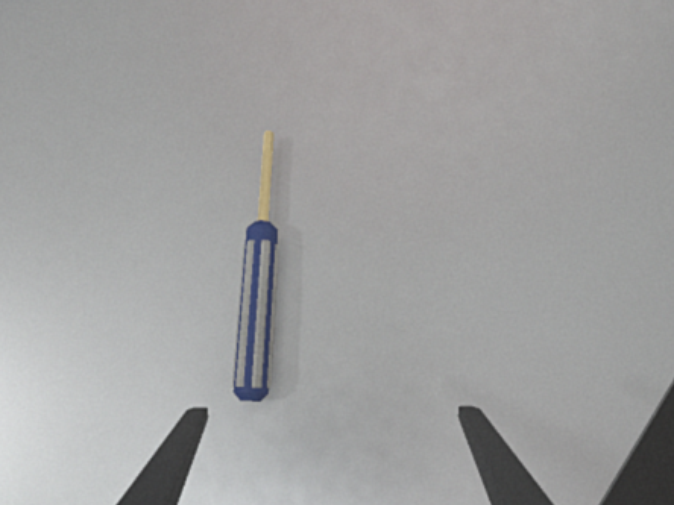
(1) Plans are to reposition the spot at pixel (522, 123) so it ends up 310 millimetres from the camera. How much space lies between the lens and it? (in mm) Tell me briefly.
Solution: Approximately 251 millimetres.
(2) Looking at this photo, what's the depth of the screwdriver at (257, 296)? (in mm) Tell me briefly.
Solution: Around 205 millimetres.
